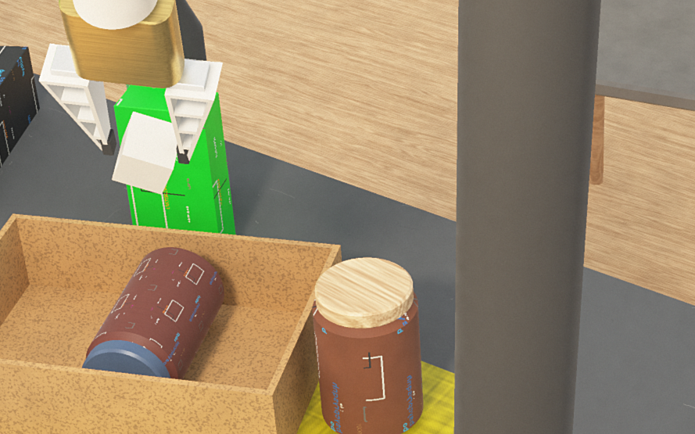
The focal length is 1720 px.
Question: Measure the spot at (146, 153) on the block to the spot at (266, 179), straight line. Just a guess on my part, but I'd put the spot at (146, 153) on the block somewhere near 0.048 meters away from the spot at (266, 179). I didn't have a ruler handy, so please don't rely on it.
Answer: ~0.604 meters

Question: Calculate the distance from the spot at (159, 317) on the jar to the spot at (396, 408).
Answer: ~0.205 meters

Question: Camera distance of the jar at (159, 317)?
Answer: ~1.376 meters

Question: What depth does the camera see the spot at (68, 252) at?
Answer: ~1.522 meters

